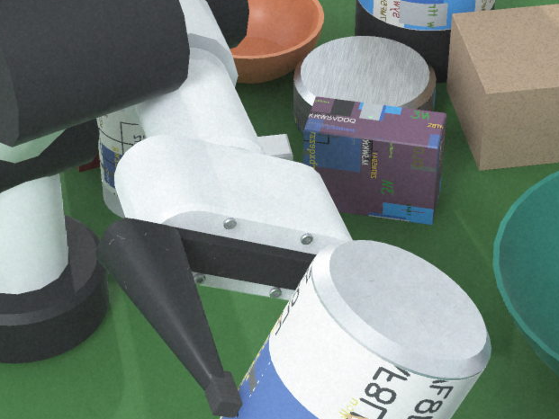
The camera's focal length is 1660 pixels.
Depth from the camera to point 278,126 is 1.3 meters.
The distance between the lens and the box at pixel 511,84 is 1.216 meters.
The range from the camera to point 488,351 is 0.7 meters.
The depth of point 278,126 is 1.3 meters.
